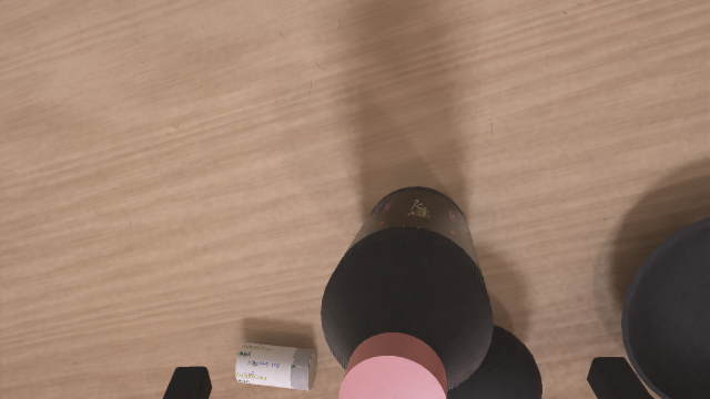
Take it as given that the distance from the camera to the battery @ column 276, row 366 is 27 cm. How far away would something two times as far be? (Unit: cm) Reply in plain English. It works out to 54 cm.
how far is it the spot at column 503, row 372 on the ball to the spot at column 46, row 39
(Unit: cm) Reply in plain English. I get 32.7 cm.
